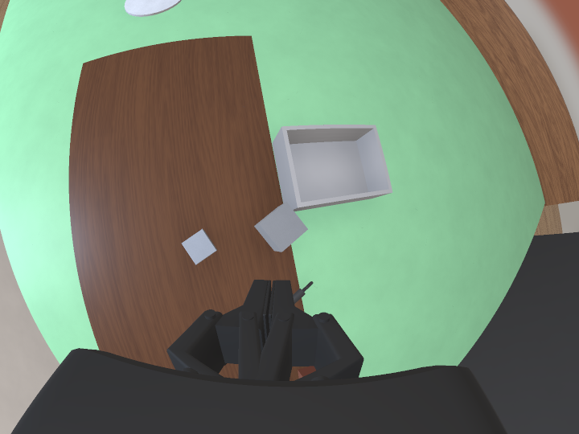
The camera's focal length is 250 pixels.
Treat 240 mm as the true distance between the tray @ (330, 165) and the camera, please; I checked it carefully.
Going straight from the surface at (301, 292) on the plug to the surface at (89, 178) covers 223 mm.
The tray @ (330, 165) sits 240 mm from the camera.
